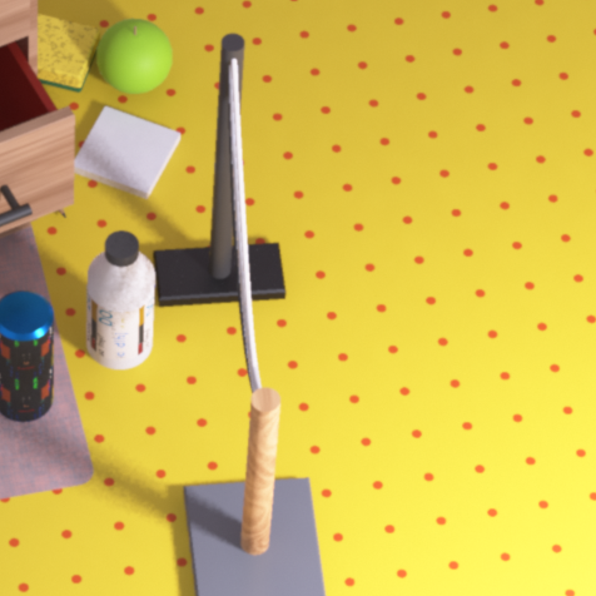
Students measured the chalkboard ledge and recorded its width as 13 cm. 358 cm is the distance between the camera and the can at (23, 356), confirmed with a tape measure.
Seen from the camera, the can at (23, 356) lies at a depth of 358 cm.
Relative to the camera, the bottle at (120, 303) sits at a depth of 362 cm.
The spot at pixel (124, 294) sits 362 cm from the camera.
